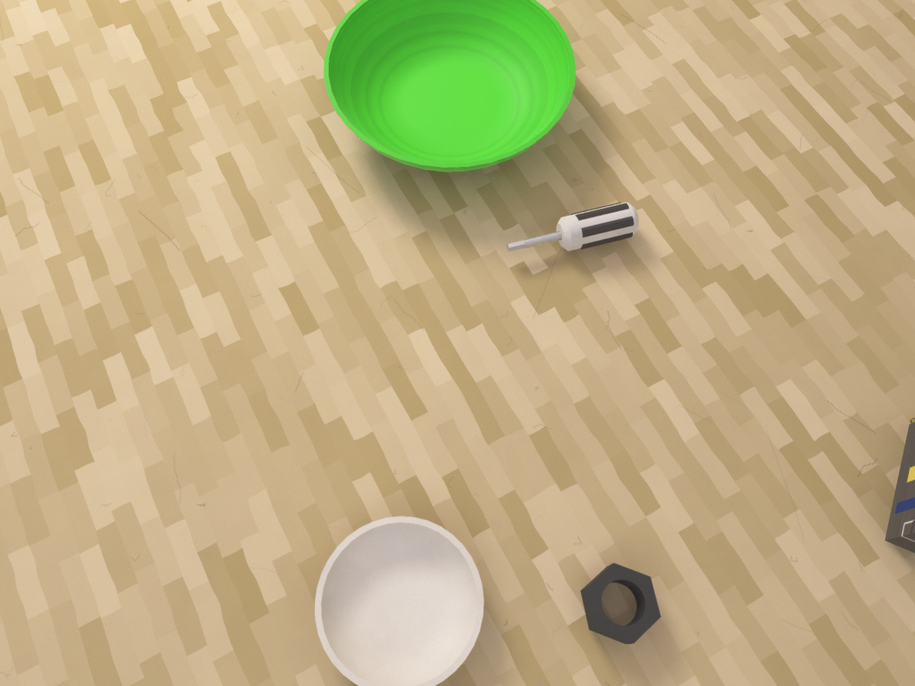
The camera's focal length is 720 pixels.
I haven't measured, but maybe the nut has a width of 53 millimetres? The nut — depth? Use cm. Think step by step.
Physical size ≈ 3.8 cm
Opposite edges: (592, 630), (649, 576)
Size in the image = √((649 - 592)² + (630 - 576)²) = 79 px
Depth = focal length × physical size / size in the image = 720 × 3.8 / 79 = 34.6 cm
